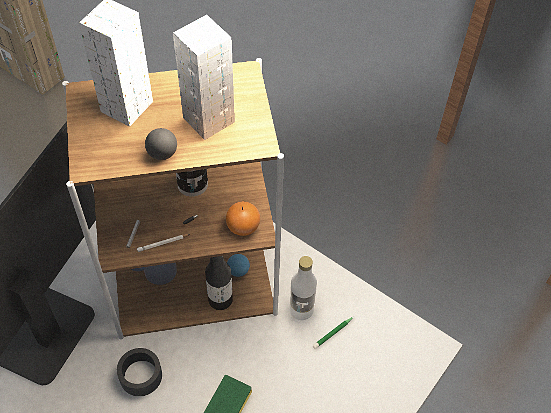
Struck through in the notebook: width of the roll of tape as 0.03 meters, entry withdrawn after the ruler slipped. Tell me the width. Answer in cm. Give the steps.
Depth ≈ 183.8 cm
Edge pixels: (118, 379), (160, 365)
Apparent size = √((160 - 118)² + (379 - 365)²) = 44 px
Focal length ≈ 810 px
Real size = depth × apparent size / focal length = 183.8 × 44 / 810 = 10.0 cm
